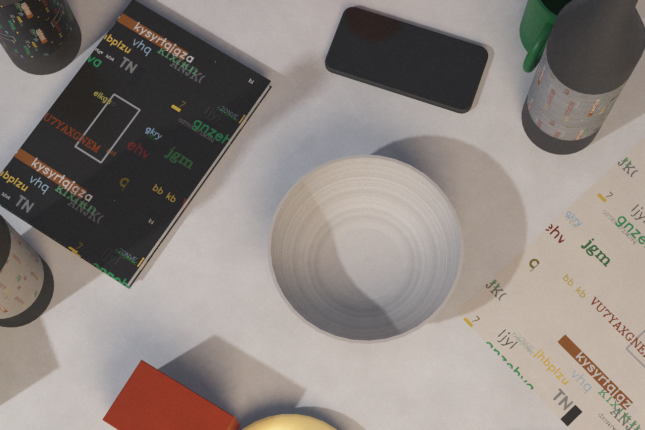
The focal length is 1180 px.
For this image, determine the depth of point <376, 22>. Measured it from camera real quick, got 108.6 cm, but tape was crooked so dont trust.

117.7 cm.

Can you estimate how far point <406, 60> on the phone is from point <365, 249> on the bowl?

19.6 cm.

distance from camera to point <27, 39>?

109.9 cm.

